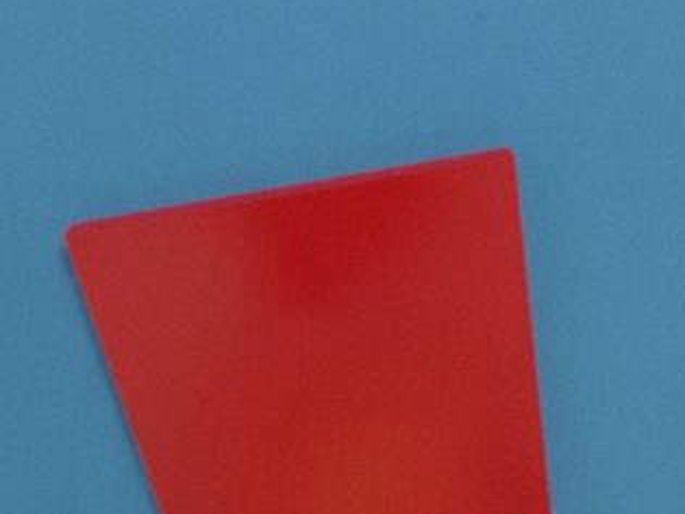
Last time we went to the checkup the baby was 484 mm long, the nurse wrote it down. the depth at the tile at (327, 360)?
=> Roughly 142 mm
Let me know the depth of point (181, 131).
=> Roughly 133 mm
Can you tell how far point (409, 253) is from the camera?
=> Roughly 134 mm
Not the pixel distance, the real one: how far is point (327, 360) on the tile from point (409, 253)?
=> Roughly 24 mm
